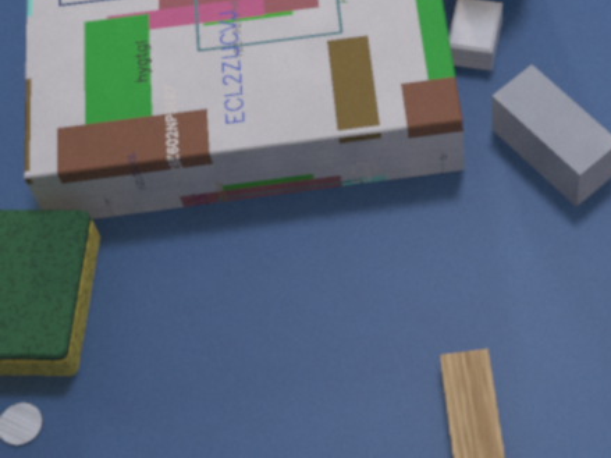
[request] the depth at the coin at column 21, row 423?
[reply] about 25.1 inches
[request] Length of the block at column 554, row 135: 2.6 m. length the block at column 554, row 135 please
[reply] About 2.6 inches, going by the photo. Is 2.6 m a typo?
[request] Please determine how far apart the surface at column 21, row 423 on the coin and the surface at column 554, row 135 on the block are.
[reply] about 10.8 inches
